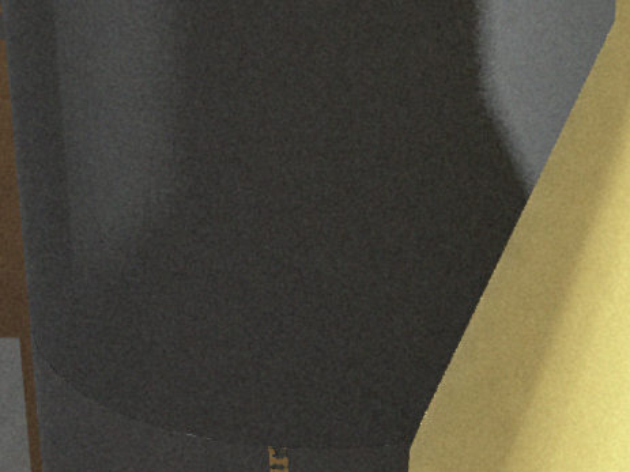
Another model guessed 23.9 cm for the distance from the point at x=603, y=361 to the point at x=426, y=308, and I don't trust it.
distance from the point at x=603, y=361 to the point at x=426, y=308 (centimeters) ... 9.1
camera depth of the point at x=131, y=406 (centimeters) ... 40.2
